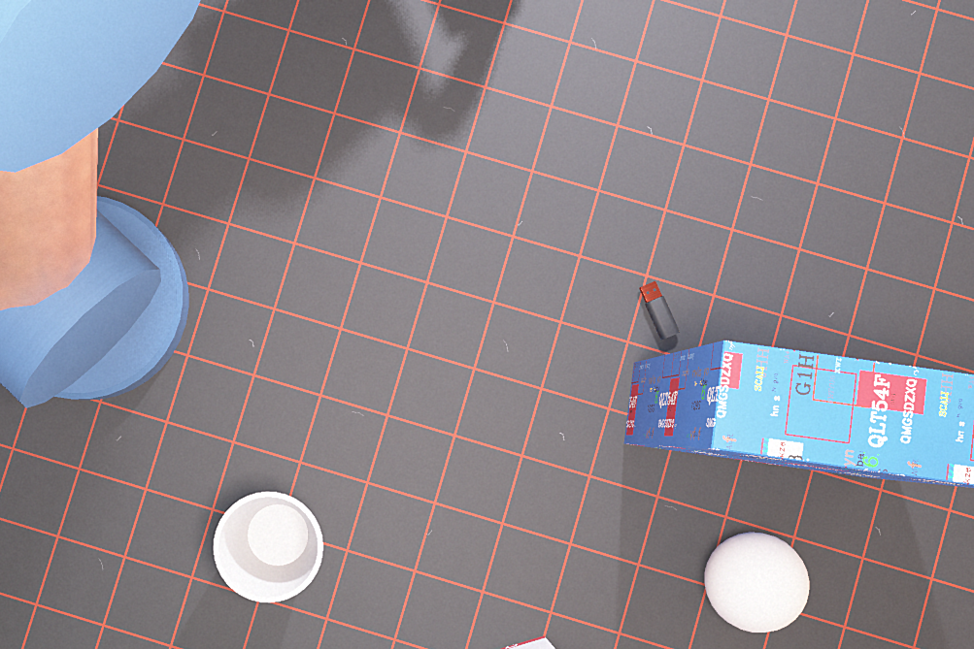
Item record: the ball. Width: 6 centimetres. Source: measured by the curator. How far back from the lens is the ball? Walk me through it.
Real size = 6.0 cm (your figure)
Opposite edges: (704, 582), (808, 582)
Apparent size = 808 - 704 = 104 px
Focal length ≈ 1100 px
Depth = focal length · real size / apparent size = 1100 · 6.0 / 104 = 63.5 cm
